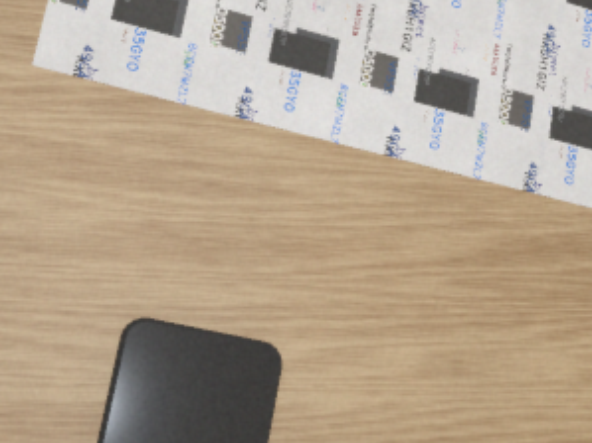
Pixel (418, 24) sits 47 cm from the camera.
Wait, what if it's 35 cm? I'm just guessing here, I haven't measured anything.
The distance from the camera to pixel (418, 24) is 47 cm.
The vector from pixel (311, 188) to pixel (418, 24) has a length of 10 cm.
